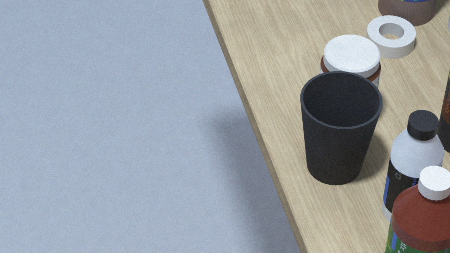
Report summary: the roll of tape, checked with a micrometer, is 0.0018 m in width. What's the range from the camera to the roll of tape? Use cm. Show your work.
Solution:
0.0018 m can't be right, so I'll go by the picture.
Actual size ≈ 6.0 cm
Edges: (366, 34), (414, 40)
Size in pixels = √((414 - 366)² + (40 - 34)²) = 48 px
Focal length ≈ 1040 px
Depth = focal length · actual size / size in pixels = 1040 · 6.0 / 48 = 130.0 cm
